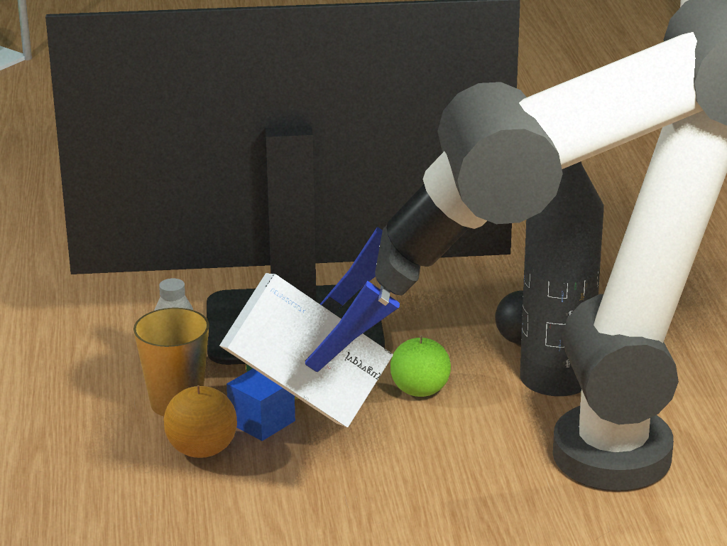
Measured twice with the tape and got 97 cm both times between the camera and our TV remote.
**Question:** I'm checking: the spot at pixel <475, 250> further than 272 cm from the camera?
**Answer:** No.

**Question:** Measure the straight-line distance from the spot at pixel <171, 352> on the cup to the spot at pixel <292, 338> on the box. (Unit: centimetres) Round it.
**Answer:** 22 cm.

